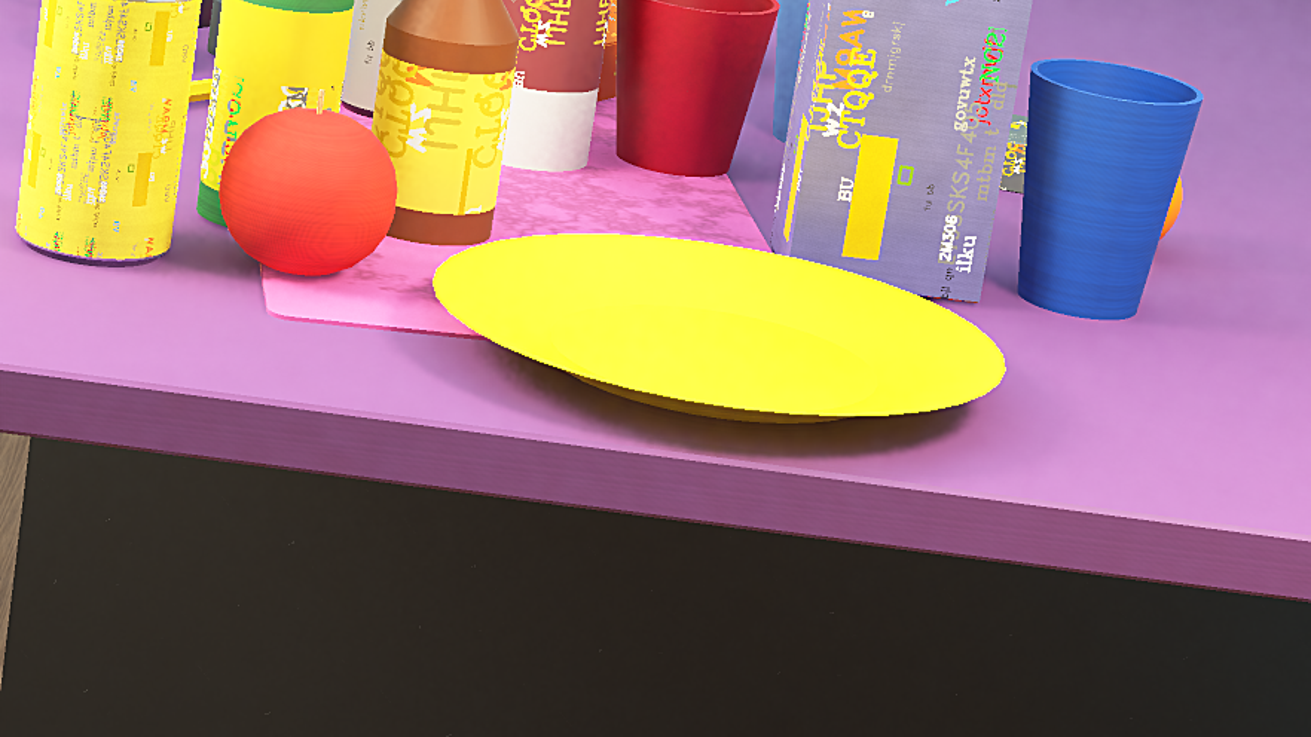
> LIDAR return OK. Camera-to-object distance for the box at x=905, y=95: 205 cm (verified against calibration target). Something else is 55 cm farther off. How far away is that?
260 cm
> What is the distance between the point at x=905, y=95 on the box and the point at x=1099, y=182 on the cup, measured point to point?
11 cm
